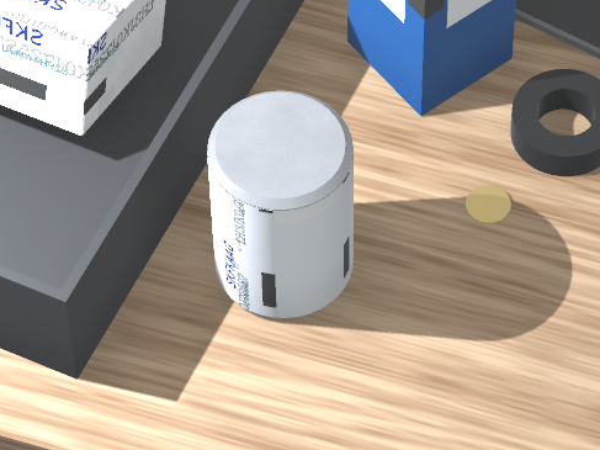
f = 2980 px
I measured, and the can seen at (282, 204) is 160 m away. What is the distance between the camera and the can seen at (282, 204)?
I think there's been a mix-up: it looks like 1.49 m, not 160 m.
